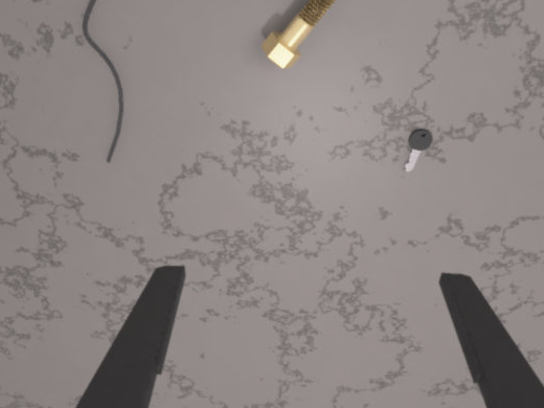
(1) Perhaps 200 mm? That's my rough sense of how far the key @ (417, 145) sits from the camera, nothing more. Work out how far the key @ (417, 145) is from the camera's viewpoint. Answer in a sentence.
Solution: The camera sees the key @ (417, 145) at a depth of 405 mm.
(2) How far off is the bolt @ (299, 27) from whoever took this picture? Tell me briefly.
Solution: The scene depth at the bolt @ (299, 27) is 331 mm.
